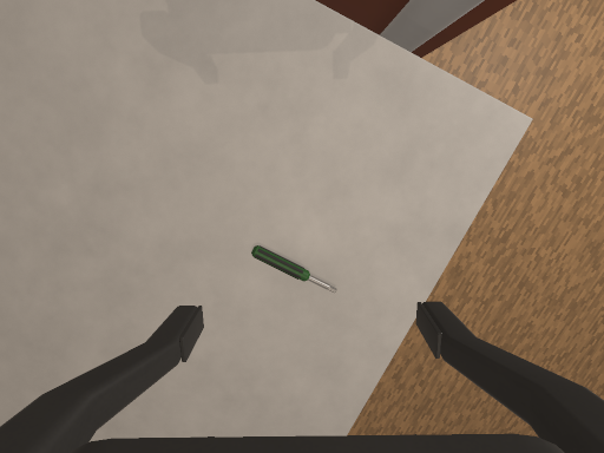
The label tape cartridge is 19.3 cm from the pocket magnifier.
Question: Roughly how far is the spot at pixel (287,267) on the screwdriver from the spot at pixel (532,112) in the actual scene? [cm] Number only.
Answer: 111.7

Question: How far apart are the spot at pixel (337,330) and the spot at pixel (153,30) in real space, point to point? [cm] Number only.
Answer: 40.5

